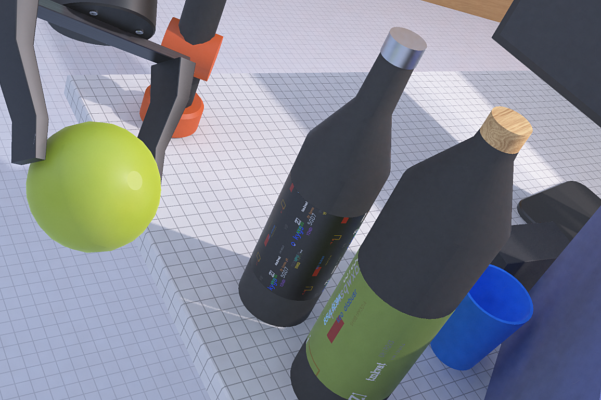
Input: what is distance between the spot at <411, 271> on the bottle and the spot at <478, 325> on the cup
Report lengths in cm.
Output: 20 centimetres
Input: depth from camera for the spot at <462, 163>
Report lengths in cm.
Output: 51.4 centimetres
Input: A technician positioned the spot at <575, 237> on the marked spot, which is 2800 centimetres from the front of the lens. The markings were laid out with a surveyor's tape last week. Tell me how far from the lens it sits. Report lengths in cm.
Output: It looks closer to 77.2 centimetres, so I'd double-check that 2800 centimetres.
